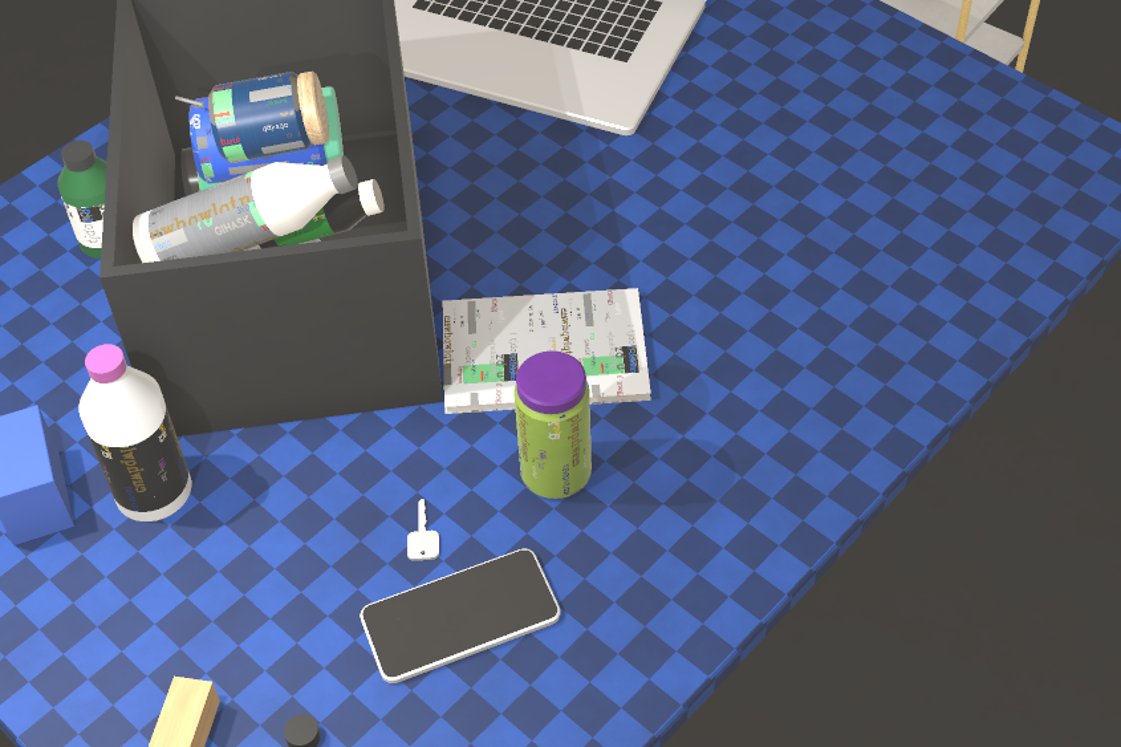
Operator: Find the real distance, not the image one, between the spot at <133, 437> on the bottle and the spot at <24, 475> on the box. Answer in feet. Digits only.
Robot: 0.4
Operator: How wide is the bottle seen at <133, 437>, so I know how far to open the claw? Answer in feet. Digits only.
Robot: 0.2
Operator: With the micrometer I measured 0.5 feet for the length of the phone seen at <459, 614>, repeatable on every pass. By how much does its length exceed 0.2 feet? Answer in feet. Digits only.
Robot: 0.3
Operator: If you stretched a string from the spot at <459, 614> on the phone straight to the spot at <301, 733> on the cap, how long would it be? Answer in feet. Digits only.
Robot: 0.5
